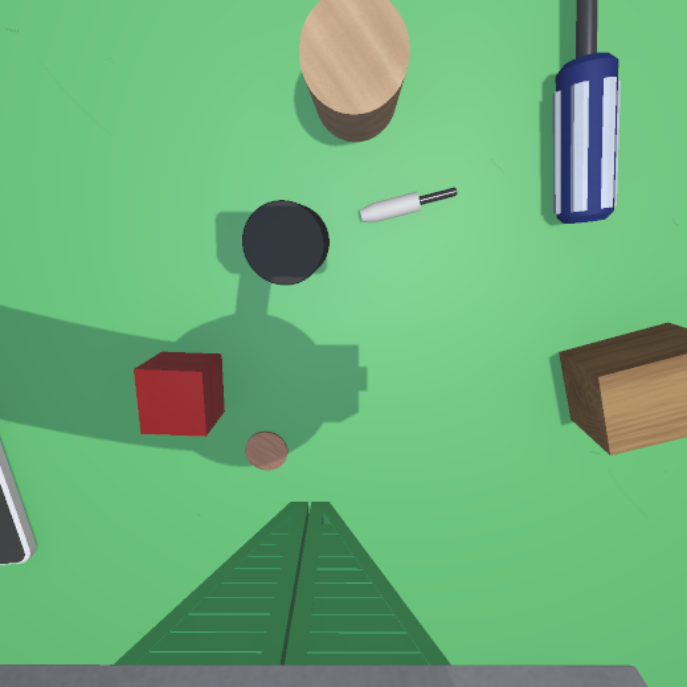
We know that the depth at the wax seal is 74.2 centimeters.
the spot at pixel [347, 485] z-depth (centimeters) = 24.7
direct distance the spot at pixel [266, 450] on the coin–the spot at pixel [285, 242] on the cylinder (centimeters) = 11.9
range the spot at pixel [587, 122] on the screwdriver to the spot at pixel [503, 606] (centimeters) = 27.2
